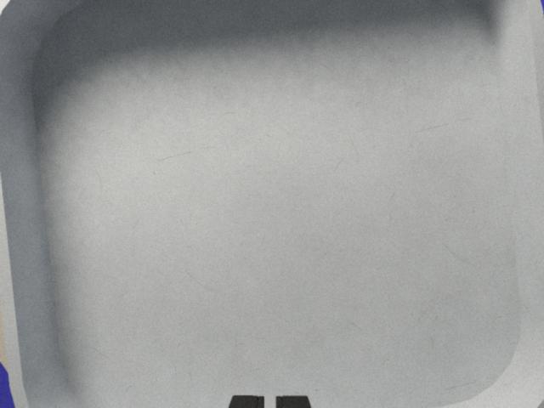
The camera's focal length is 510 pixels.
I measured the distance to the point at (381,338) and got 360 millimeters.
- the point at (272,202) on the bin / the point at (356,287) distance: 84 millimeters
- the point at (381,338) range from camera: 360 millimeters
